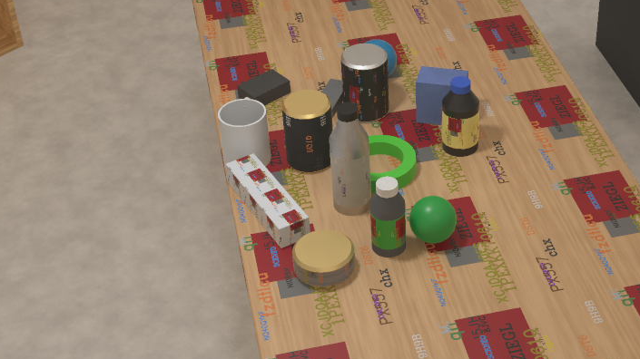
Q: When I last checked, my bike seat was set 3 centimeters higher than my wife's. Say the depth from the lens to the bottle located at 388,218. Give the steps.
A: True size: about 4.7 cm
Edges: (370, 217), (405, 217)
Apparent size = 405 - 370 = 35 px
Focal length: about 1170 px
Distance from the camera = focal length * true size / apparent size = 1170 * 4.7 / 35 = 157.1 cm
